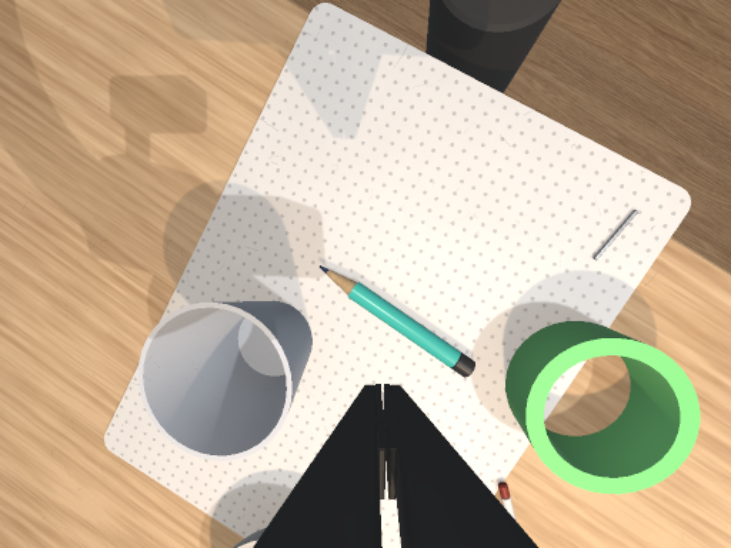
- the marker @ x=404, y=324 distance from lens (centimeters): 26
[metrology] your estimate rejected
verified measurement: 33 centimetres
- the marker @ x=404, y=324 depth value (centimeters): 33
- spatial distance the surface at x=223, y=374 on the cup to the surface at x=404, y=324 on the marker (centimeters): 17
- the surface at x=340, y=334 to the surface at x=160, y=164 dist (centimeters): 25
